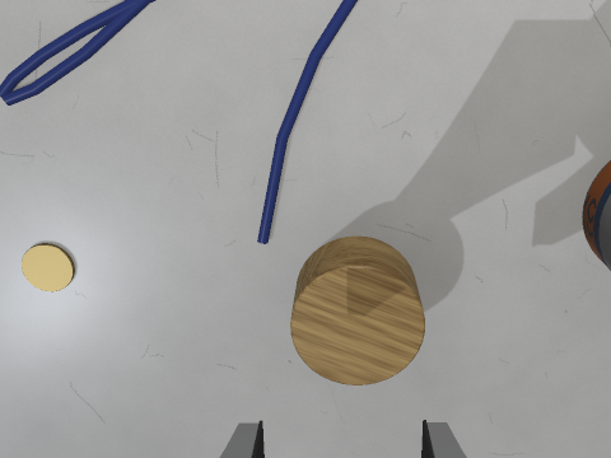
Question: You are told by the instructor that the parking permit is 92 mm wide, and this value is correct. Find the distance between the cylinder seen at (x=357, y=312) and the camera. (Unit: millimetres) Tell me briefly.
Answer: I'd estimate 220 mm.

